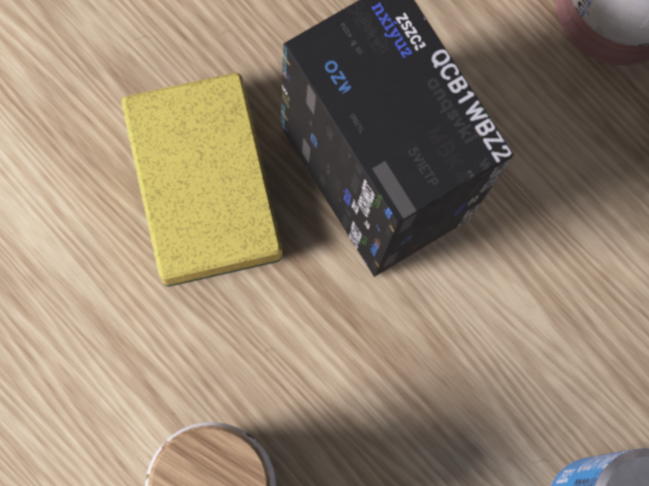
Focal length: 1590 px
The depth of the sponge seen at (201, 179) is 868 mm.
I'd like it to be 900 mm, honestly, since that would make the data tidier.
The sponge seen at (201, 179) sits 868 mm from the camera.
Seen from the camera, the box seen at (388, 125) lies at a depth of 736 mm.
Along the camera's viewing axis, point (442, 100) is 739 mm out.
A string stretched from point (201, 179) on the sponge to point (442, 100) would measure 180 mm.
